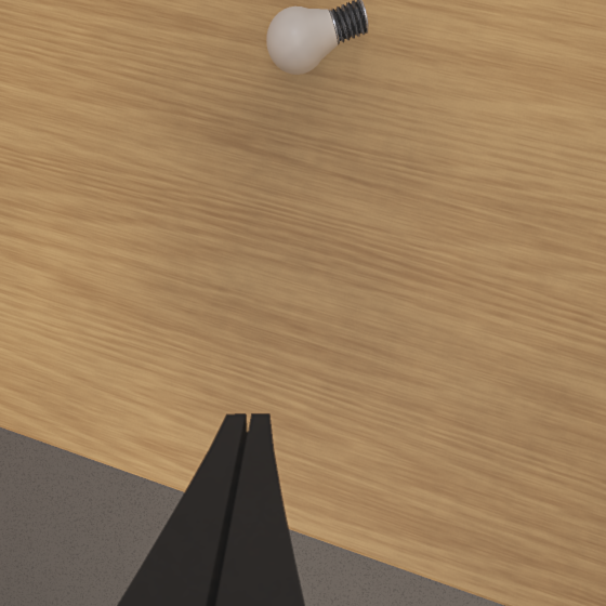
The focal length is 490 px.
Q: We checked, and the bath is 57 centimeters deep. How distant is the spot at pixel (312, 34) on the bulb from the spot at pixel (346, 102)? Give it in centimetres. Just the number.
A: 3
